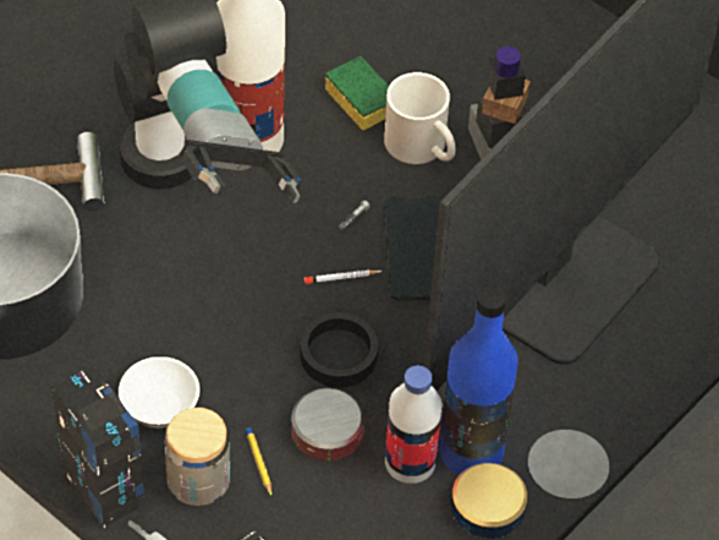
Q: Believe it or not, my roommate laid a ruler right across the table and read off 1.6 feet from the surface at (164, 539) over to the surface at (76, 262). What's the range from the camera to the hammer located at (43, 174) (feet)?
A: 12.9 feet
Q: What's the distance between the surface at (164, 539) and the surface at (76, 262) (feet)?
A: 1.6 feet
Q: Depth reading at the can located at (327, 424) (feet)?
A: 11.9 feet
